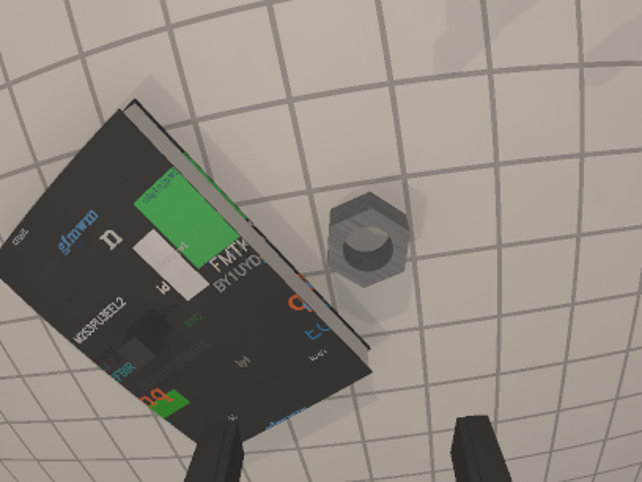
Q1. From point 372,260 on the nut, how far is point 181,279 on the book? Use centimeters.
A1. 9.8 centimetres

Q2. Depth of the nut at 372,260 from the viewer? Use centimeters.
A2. 26.6 centimetres

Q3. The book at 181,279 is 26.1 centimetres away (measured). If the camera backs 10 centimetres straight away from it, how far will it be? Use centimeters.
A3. 36.1 centimetres

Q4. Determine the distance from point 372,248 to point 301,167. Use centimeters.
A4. 5.7 centimetres

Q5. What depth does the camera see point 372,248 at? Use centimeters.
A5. 27.5 centimetres

